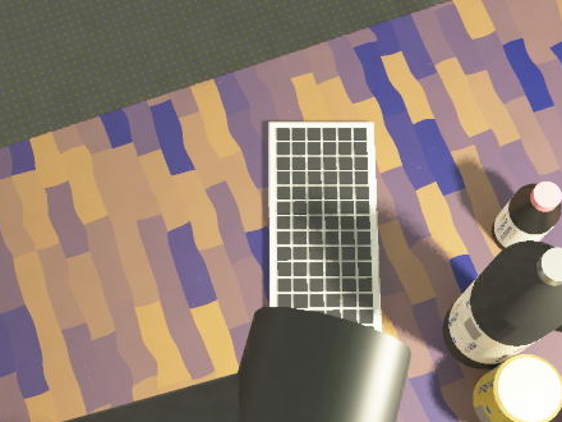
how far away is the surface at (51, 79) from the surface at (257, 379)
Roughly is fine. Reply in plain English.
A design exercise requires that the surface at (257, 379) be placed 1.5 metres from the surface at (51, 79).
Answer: The Euclidean distance from the surface at (257, 379) to the surface at (51, 79) measures 1.76 metres.
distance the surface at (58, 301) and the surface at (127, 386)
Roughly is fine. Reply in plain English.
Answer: From the surface at (58, 301) to the surface at (127, 386) it is 0.13 metres.
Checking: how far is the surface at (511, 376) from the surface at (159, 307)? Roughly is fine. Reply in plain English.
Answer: Measured in 3D, the distance from the surface at (511, 376) to the surface at (159, 307) is 0.41 metres.
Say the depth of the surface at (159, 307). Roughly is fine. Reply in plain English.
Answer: The camera is separated from the surface at (159, 307) by 1.11 metres.
